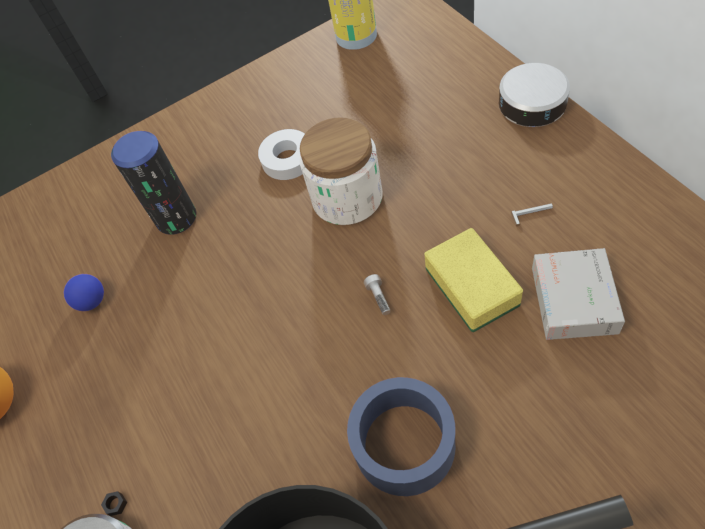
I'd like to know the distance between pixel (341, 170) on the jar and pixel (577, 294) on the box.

27.5 centimetres

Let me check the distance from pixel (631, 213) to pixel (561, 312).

17.2 centimetres

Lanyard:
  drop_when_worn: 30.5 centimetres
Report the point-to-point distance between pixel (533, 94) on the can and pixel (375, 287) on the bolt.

31.9 centimetres

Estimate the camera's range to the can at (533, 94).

81.3 centimetres

